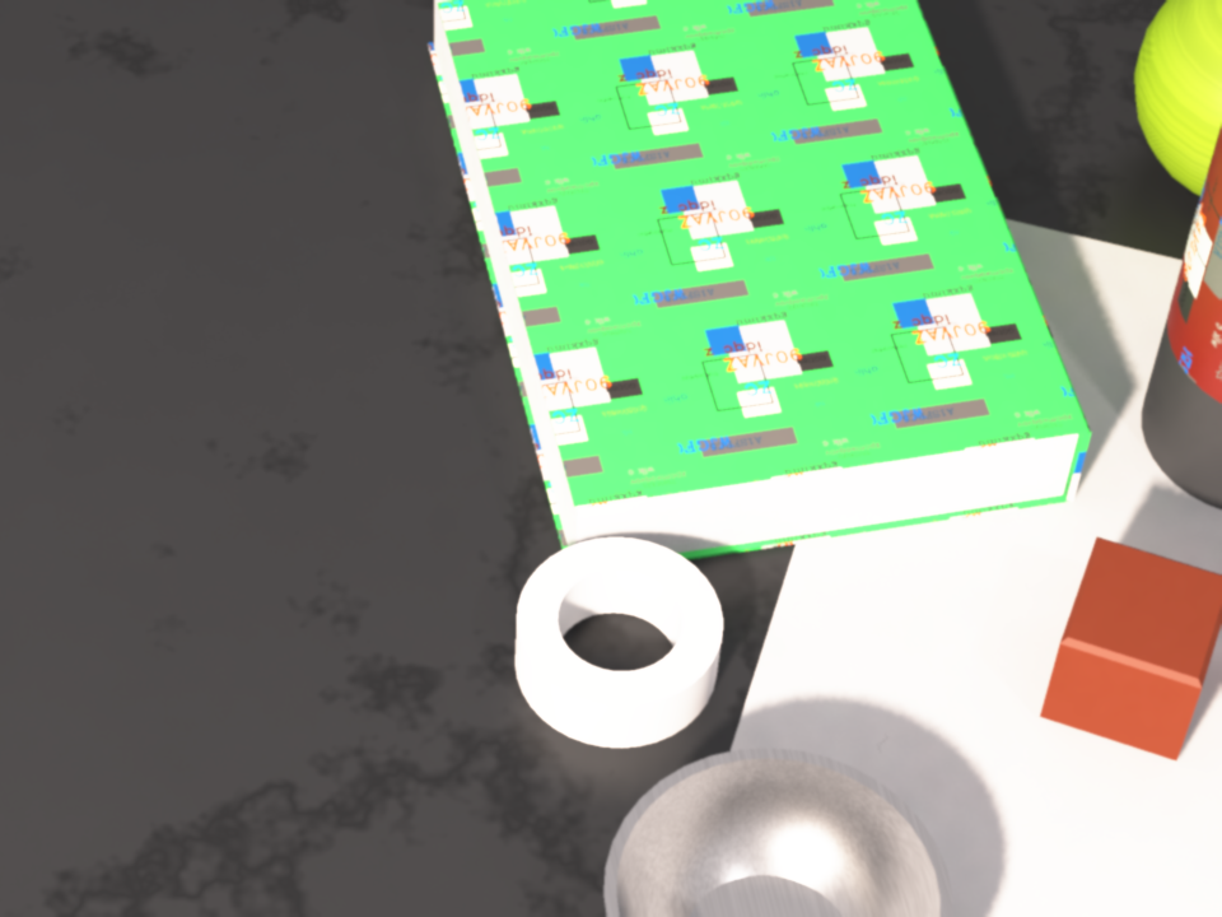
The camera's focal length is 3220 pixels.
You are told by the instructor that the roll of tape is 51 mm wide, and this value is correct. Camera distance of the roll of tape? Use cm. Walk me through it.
Real size = 5.1 cm (your figure)
Opposite edges: (517, 634), (719, 651)
Size in the image = sqrt((719 - 517)**2 + (651 - 634)**2) = 203 px
Distance from the camera = focal length * real size / size in the image = 3220 * 5.1 / 203 = 80.9 cm
